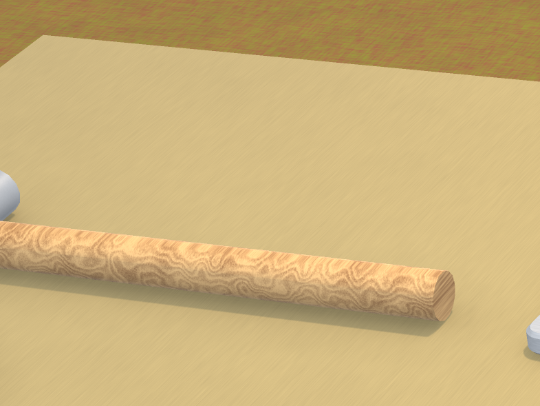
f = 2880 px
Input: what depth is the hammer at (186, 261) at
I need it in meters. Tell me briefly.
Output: About 1.45 metres.
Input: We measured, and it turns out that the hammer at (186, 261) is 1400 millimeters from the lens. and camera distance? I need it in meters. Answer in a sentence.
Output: The stated value is 1.4 metres.
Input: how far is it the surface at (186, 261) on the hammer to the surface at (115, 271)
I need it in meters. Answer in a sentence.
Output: It comes to 0.04 metres.
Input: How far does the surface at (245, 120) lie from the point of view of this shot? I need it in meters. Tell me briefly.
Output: Depth: 1.58 metres.
